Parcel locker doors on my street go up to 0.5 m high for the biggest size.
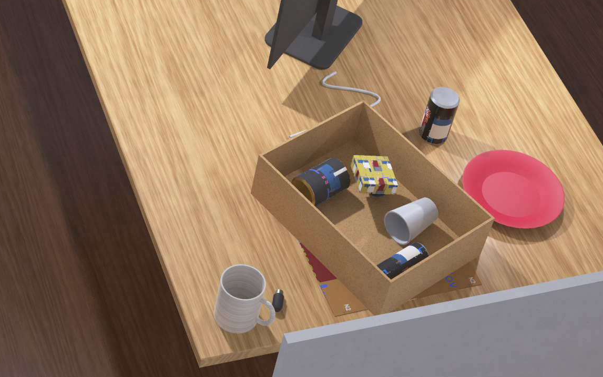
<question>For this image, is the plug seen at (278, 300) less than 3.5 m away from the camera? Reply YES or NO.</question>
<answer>YES</answer>
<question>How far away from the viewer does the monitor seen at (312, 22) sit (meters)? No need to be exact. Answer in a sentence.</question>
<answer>It's 3.6 m away.</answer>
